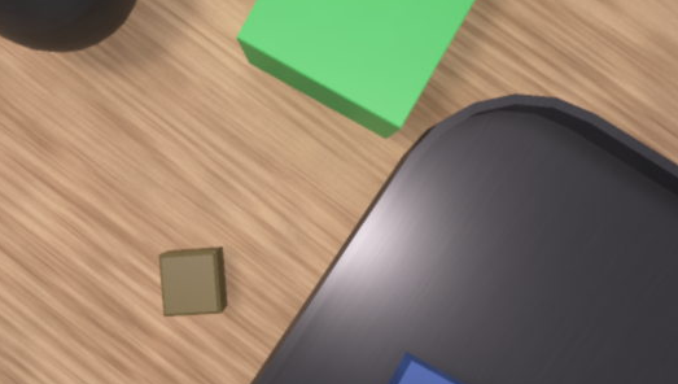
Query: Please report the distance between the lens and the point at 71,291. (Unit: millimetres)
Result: 165 millimeters.
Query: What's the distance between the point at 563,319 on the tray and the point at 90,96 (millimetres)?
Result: 181 millimeters.
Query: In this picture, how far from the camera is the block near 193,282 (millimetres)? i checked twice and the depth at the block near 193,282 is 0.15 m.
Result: 150 millimeters.
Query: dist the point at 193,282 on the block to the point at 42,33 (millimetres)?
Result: 85 millimeters.
